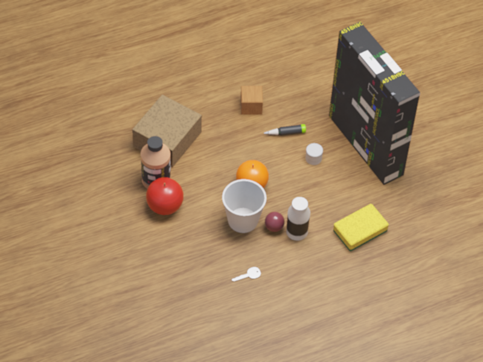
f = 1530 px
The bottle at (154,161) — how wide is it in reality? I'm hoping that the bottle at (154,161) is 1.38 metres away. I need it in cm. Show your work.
Depth ≈ 300.6 cm
Endpoints: (141, 162), (169, 161)
Size in pixels = √((169 - 141)² + (162 - 161)²) = 28 px
True size = depth · size in pixels / focal length = 300.6 · 28 / 1530 = 5.5 cm
